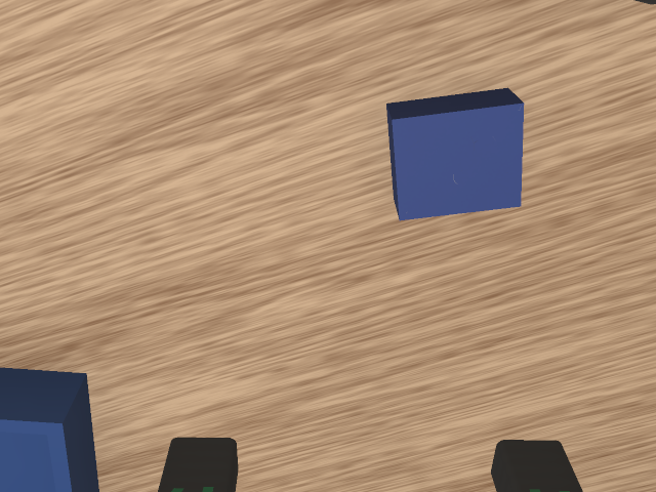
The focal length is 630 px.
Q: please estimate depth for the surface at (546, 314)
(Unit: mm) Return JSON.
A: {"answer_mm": 201}
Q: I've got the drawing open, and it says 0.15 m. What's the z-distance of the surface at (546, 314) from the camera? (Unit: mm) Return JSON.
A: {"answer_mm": 150}
